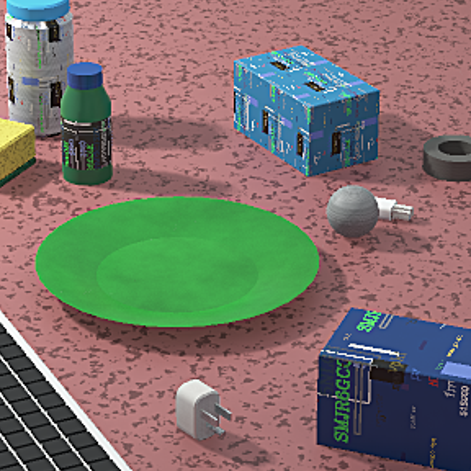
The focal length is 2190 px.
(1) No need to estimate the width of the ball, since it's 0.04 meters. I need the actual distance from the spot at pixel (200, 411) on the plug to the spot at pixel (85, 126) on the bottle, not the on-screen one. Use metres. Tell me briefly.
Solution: Straight line: 0.42 meters.
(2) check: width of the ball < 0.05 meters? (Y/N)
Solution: Y
